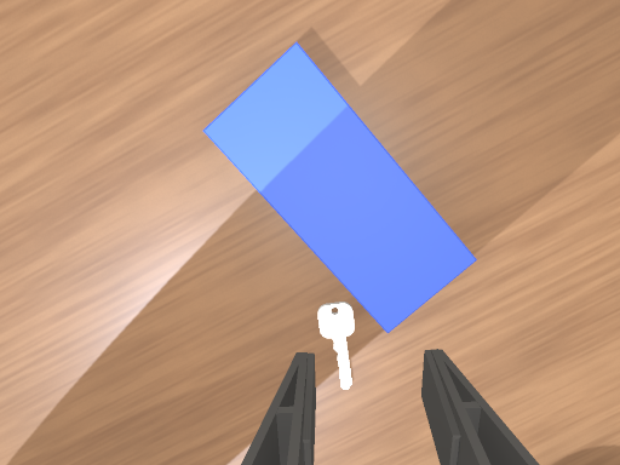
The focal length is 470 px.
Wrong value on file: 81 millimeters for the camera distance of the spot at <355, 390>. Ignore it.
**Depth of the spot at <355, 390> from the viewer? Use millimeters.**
260

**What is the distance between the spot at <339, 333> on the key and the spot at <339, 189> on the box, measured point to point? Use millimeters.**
80

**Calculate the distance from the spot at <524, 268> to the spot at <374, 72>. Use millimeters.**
128

